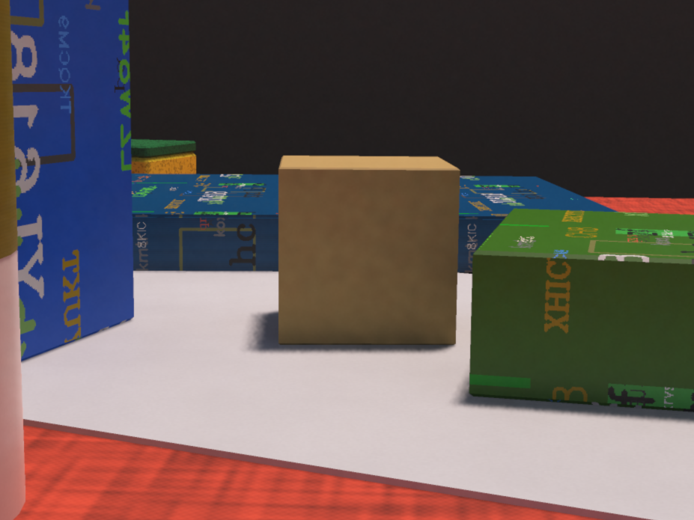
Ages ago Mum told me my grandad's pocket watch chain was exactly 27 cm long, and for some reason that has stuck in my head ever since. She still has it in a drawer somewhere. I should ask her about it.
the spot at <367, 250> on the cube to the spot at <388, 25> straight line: 62.4 cm
